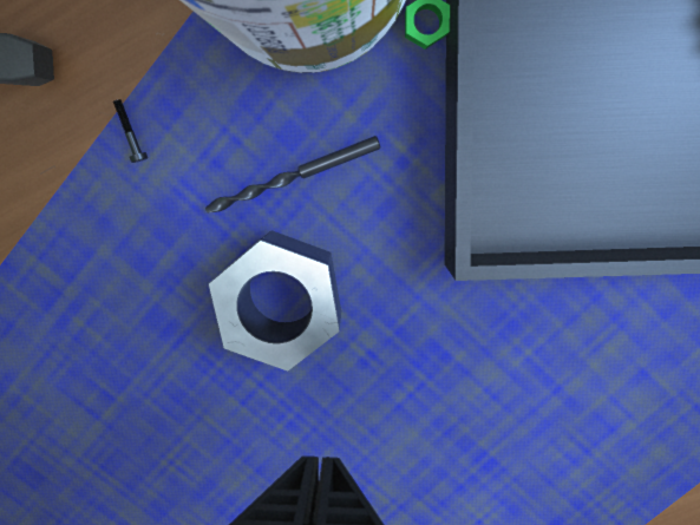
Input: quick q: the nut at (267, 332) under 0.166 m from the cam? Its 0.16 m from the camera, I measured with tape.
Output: Yes.
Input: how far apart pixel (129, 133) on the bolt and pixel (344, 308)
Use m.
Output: 0.088 m
